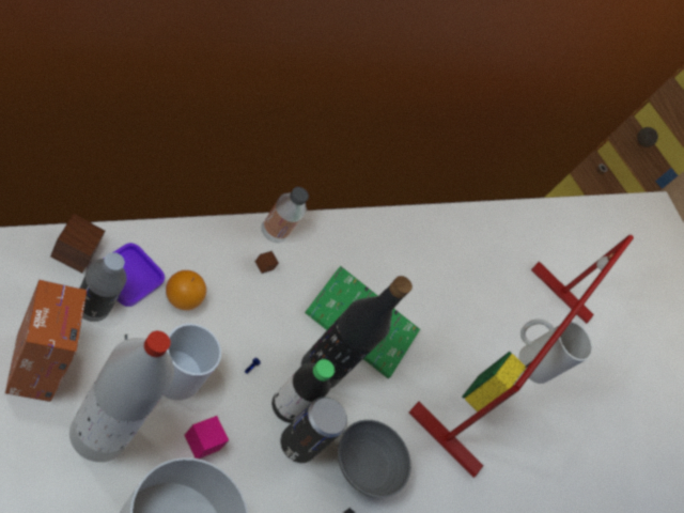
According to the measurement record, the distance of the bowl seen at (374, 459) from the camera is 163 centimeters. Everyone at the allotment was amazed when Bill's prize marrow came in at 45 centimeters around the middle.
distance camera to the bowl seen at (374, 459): 163 centimeters
